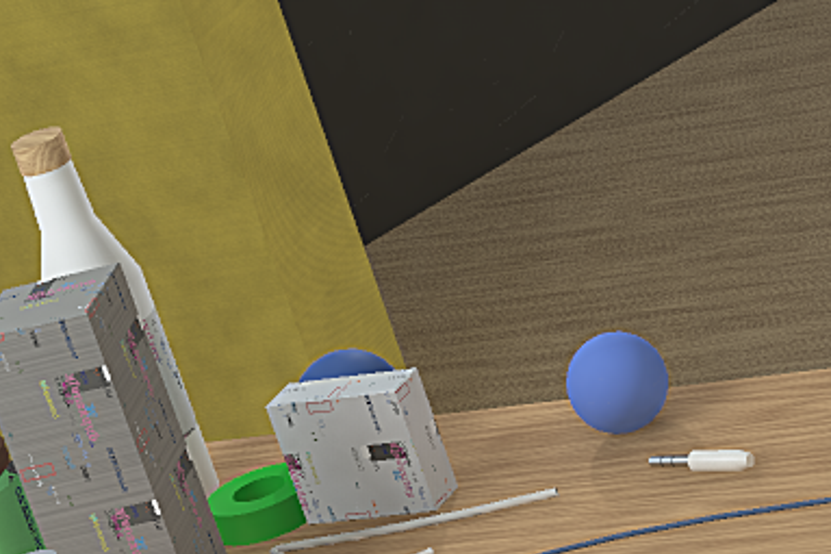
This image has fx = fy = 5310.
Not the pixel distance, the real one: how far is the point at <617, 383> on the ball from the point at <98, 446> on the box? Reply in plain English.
It's about 1 foot.

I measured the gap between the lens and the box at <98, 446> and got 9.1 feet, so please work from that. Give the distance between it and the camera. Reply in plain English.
The depth is 9.1 feet.

